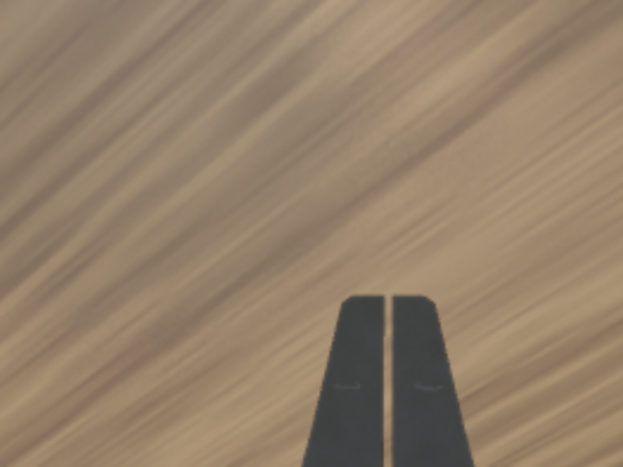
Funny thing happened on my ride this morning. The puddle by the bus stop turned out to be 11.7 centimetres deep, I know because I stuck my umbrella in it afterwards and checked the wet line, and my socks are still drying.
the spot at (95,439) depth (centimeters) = 24.4
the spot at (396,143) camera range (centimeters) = 18.4
